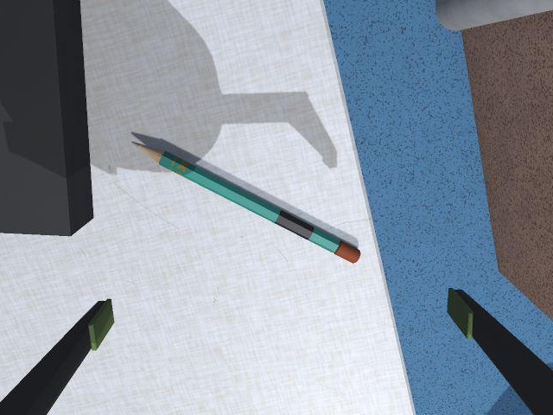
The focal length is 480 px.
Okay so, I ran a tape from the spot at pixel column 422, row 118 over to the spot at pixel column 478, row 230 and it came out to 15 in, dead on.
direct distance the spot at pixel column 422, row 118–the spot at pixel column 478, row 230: 15 in
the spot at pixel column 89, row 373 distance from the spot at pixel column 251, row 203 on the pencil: 8 in
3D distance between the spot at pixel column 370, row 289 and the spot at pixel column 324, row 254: 2 in
